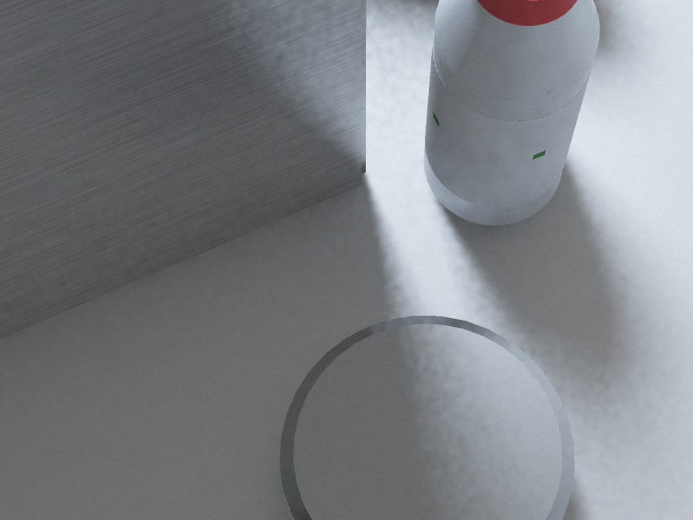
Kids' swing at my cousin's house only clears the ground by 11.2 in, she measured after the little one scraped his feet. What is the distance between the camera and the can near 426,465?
18 in
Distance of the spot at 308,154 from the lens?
19.2 in
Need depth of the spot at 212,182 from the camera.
18.7 in
